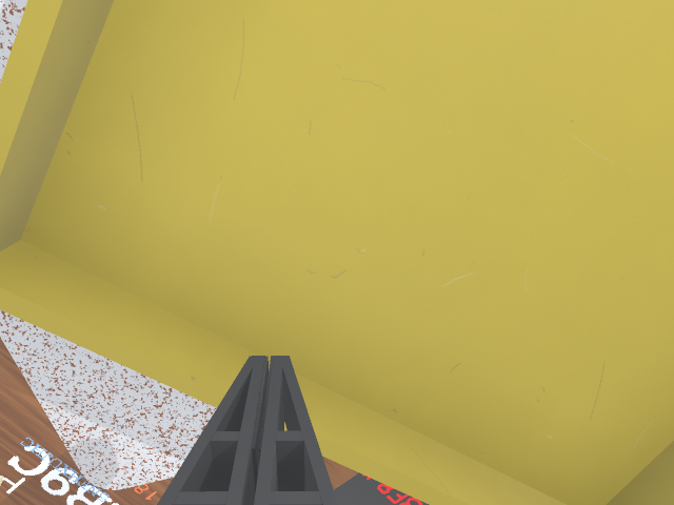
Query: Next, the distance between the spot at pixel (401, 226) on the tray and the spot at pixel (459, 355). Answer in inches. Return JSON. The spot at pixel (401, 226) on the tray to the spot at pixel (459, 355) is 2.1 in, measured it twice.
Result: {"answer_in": 2.1}
